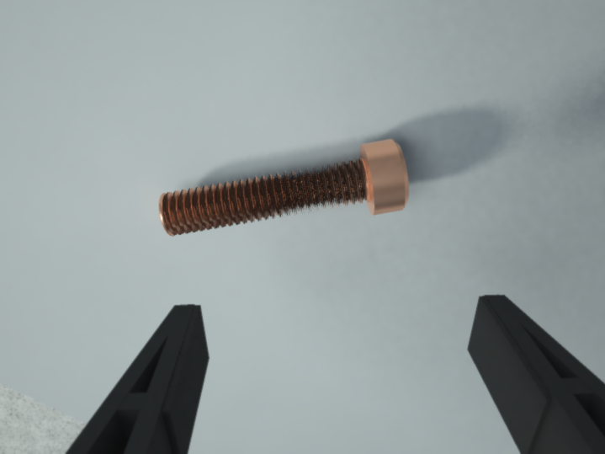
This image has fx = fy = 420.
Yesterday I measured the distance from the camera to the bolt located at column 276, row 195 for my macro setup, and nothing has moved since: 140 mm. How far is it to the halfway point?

70 mm

